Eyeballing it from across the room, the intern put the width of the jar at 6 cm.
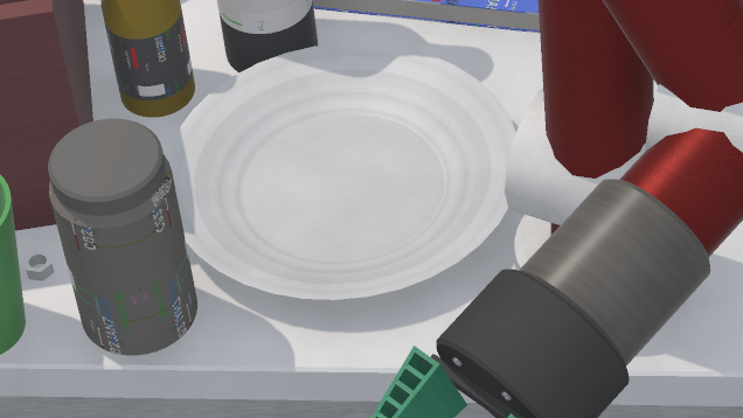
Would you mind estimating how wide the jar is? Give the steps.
Distance: about 125.7 cm
Edge pixels: (63, 251), (181, 222)
Apparent size = sqrt((181 - 63)^2 + (251 - 222)^2) = 122 px
Focal length: about 2280 px
Real size = distance * apparent size / focal length = 125.7 * 122 / 2280 = 6.7 cm
